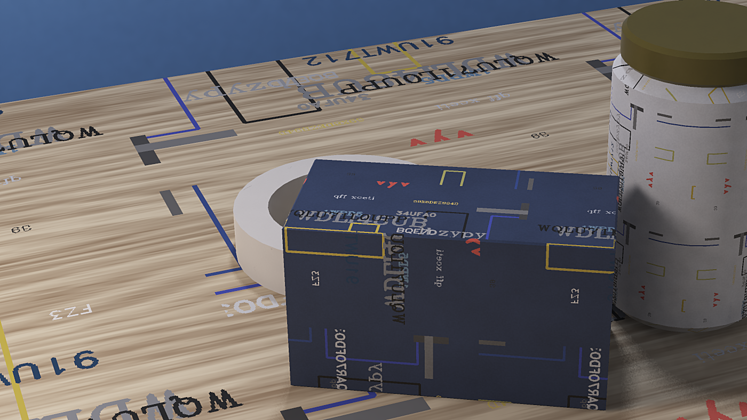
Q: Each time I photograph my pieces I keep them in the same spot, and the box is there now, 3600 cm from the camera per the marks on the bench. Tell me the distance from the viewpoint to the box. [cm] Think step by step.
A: 3600 cm can't be right, so I'll go by the picture.
True size ≈ 13.2 cm
Edges: (284, 273), (612, 293)
Apparent size = √((612 − 284)² + (293 − 273)²) = 329 px
Focal length ≈ 1510 px
Depth = focal length × true size ÷ apparent size = 1510 × 13.2 ÷ 329 = 60.6 cm
